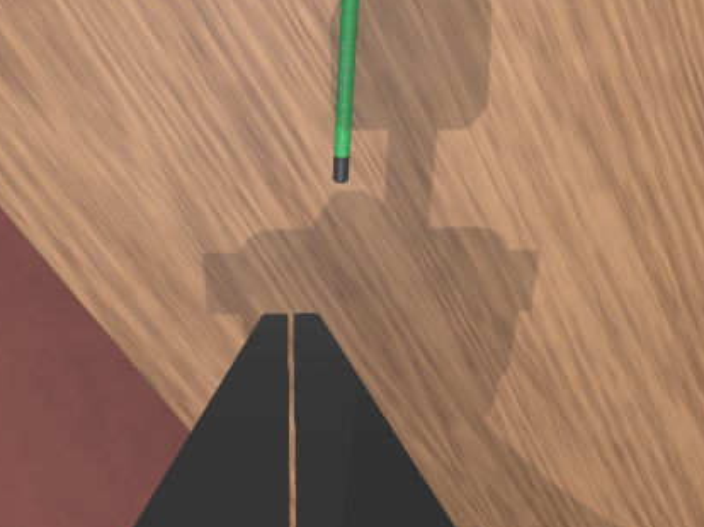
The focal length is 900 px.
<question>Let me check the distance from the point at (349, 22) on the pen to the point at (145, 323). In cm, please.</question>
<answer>19 cm</answer>
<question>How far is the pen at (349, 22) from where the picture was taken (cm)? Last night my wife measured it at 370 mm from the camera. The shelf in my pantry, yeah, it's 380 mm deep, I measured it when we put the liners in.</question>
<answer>37 cm</answer>
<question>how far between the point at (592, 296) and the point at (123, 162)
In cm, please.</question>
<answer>24.2 cm</answer>
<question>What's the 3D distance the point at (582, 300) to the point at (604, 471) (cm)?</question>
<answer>12.8 cm</answer>
